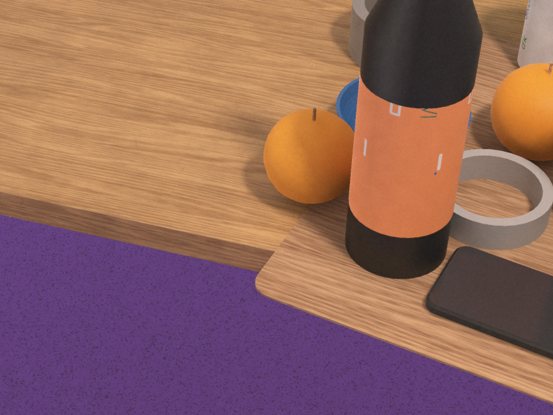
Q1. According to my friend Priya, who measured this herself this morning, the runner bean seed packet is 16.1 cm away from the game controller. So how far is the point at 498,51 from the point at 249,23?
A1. 23.5 cm

